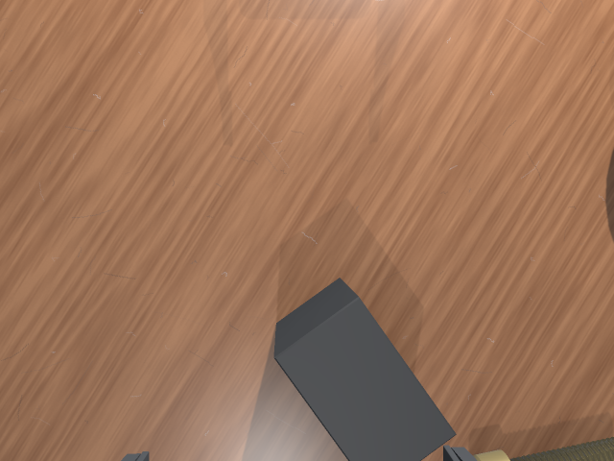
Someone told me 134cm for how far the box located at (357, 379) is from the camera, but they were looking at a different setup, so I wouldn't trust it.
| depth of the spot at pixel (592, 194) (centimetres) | 30.8 |
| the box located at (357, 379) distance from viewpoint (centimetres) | 22.4 |
